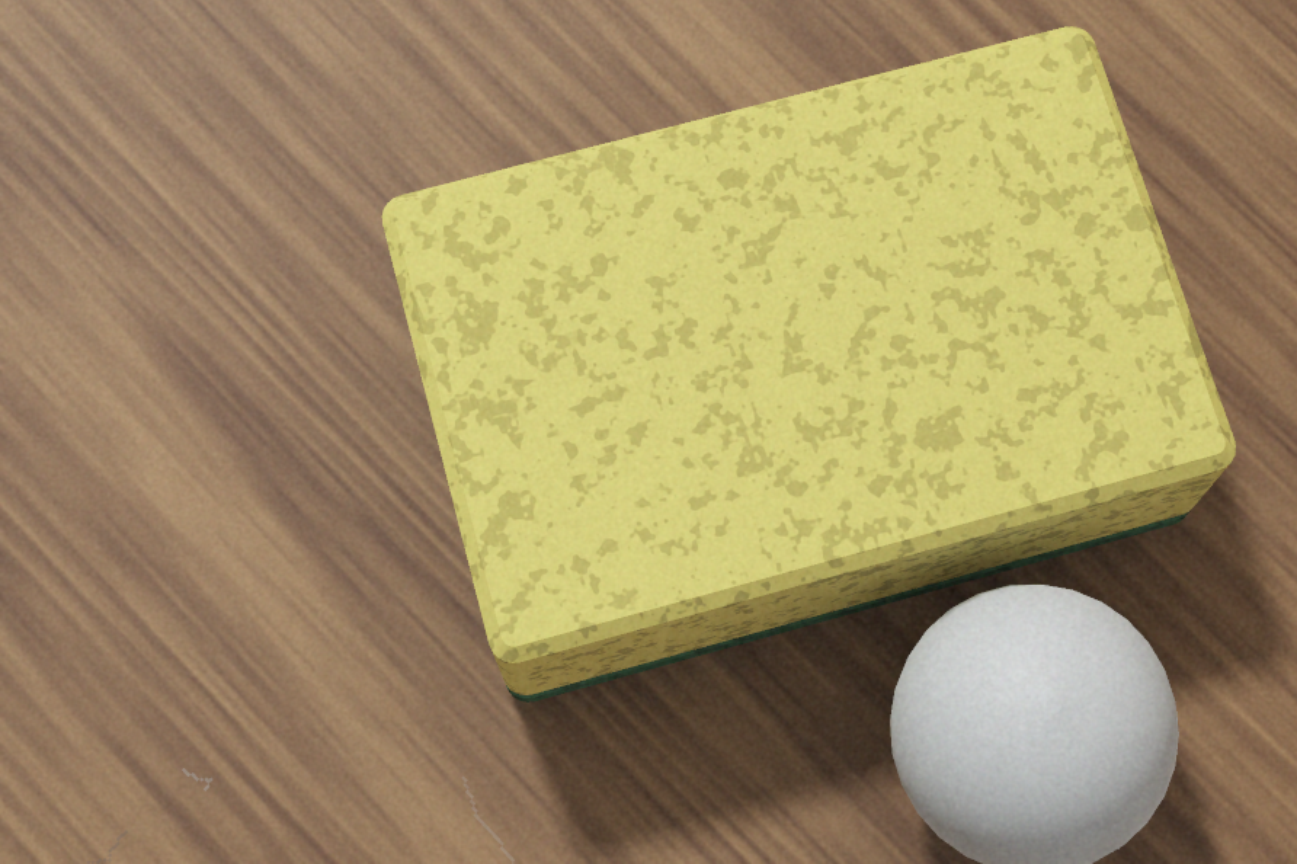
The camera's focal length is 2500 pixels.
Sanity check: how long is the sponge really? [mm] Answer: close to 113 millimeters
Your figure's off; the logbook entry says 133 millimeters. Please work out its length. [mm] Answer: 133 millimeters.
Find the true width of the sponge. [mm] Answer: 94 millimeters wide.
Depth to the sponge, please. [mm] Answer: 438 millimeters from the camera.
